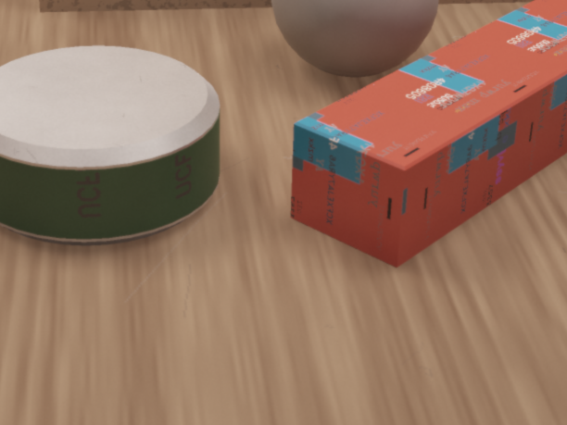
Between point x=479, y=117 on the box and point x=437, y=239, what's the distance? Approximately 4.2 cm.
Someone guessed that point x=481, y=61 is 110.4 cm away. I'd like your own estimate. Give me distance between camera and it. It's about 47.1 cm away.
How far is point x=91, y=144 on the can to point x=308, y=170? That's roughly 7 cm.
